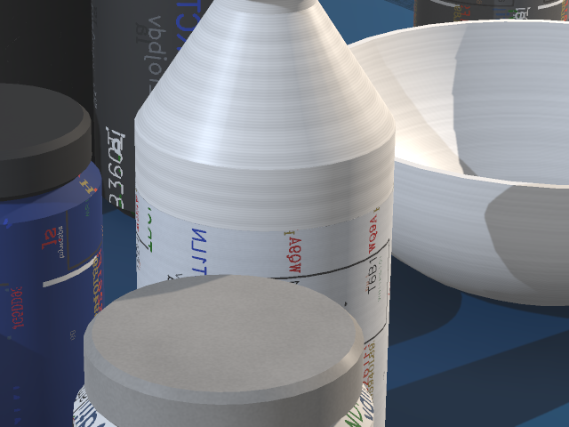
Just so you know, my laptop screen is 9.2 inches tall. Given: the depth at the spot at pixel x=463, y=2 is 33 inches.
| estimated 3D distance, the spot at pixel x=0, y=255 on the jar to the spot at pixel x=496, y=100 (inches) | 11.3 |
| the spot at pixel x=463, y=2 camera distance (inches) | 33 |
